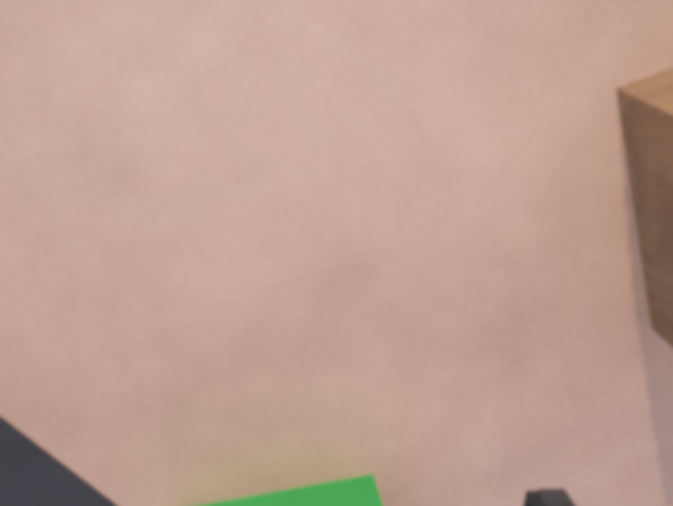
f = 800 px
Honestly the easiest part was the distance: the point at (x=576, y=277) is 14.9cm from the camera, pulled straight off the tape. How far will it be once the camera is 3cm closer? 11.9cm.
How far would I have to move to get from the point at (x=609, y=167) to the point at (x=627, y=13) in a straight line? 2.5cm.
